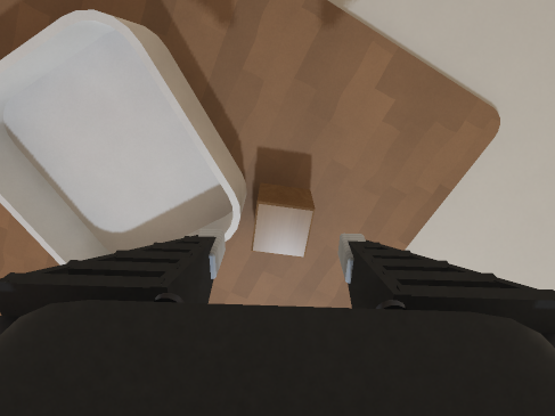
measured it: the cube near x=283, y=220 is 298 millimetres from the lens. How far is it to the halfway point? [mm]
149

